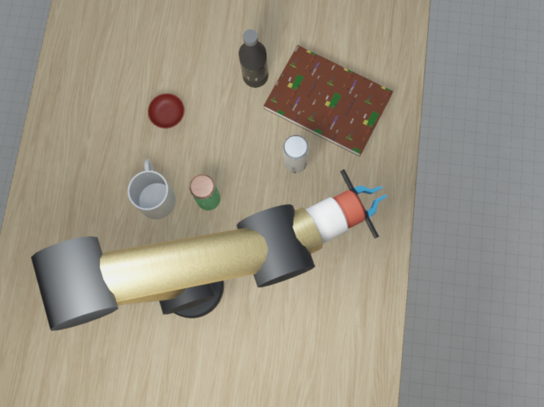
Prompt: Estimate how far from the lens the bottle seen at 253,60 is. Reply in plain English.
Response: Maybe 1.66 m.

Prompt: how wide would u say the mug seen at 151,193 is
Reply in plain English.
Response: Around 0.11 m across.

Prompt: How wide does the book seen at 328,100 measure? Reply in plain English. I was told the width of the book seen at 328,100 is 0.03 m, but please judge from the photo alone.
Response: My estimate is 0.17 m.

